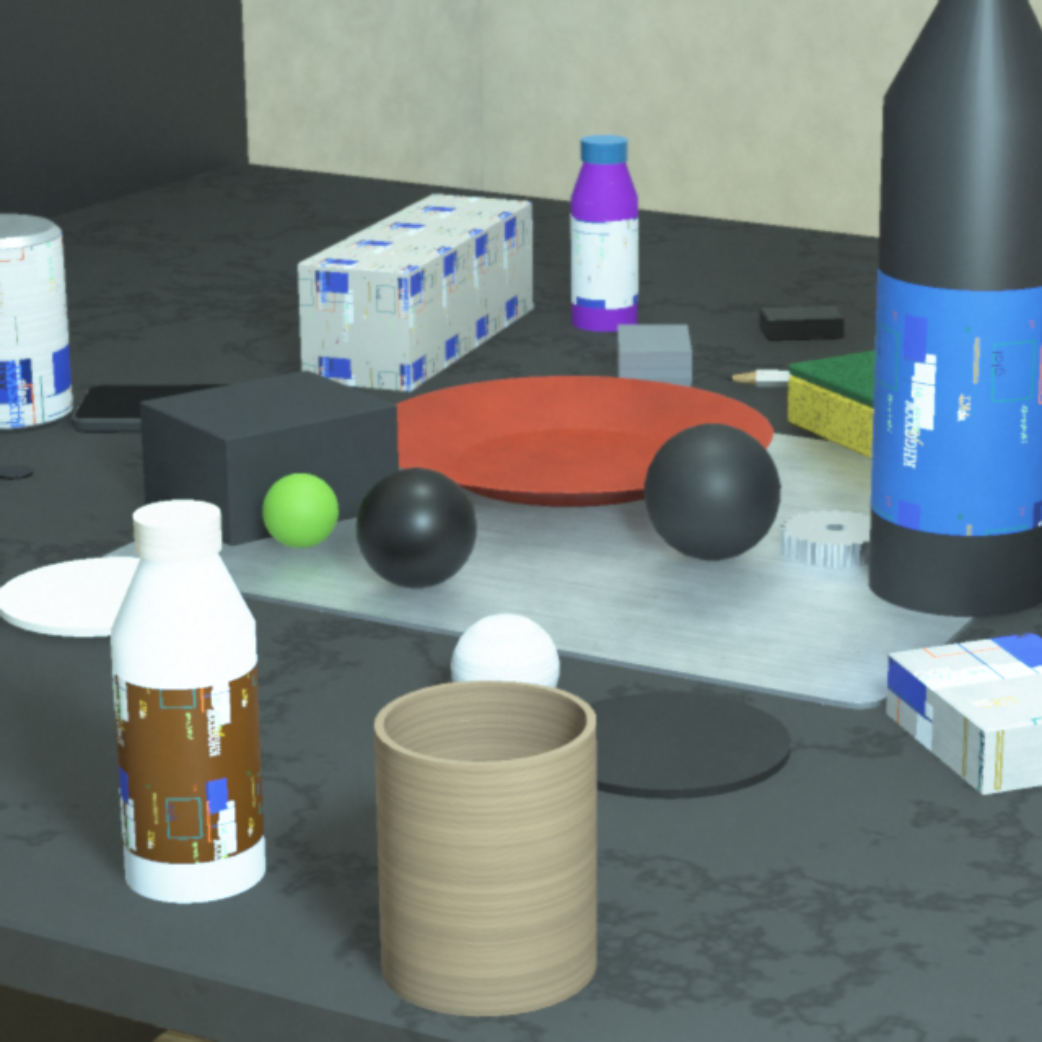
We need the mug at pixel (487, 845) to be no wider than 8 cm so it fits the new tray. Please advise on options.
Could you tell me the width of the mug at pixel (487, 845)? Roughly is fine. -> approx. 7 cm
